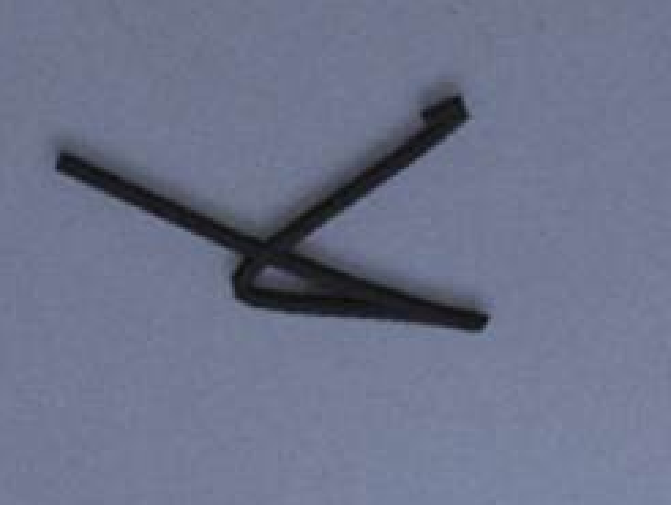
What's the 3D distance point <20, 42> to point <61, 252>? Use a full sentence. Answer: A string stretched from point <20, 42> to point <61, 252> would measure 5.3 cm.
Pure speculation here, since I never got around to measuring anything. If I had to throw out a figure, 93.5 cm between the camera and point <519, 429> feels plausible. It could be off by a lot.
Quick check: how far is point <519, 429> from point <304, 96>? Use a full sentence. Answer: From point <519, 429> to point <304, 96> it is 10.2 cm.
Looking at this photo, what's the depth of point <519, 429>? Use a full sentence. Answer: Relative to the camera, point <519, 429> sits at a depth of 35.4 cm.
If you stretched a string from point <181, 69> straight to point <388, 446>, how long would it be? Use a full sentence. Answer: Going straight from point <181, 69> to point <388, 446> covers 11 cm.
